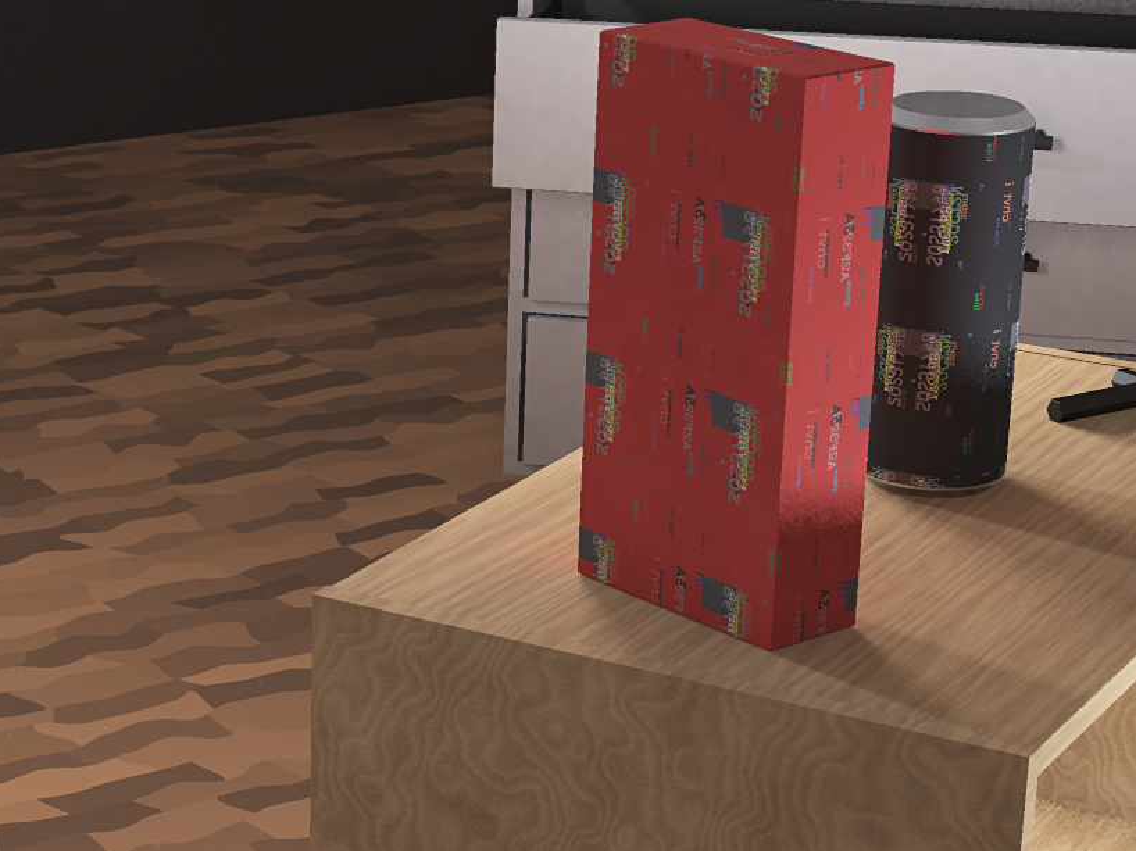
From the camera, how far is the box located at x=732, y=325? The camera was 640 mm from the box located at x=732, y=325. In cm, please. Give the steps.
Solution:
Distance from the camera = 64.0 cm (given)
So the depth is 64.0 cm.
